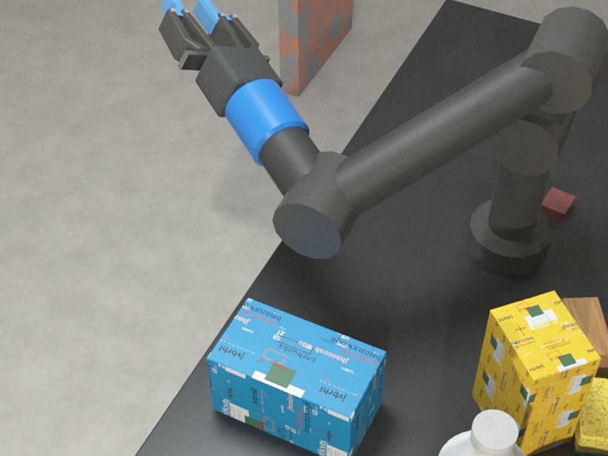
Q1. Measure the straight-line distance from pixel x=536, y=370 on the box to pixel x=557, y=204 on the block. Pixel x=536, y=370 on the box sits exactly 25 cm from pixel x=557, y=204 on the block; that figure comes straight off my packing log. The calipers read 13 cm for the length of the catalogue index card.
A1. 25 cm

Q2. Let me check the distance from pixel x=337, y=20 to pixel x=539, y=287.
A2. 112.1 cm

